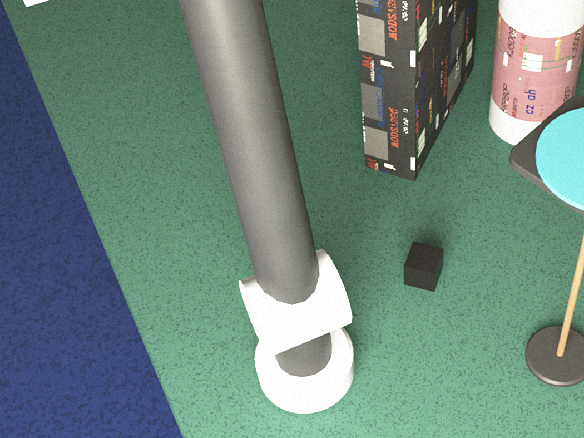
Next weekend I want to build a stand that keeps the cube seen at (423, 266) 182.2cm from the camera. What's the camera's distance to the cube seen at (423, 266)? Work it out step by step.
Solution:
Real size ≈ 3.5 cm
Endpoints: (405, 261), (441, 271)
Apparent size = √((441 - 405)² + (271 - 261)²) = 37 px
Focal length ≈ 990 px
Depth = focal length · real size / apparent size = 990 · 3.5 / 37 = 93.6 cm
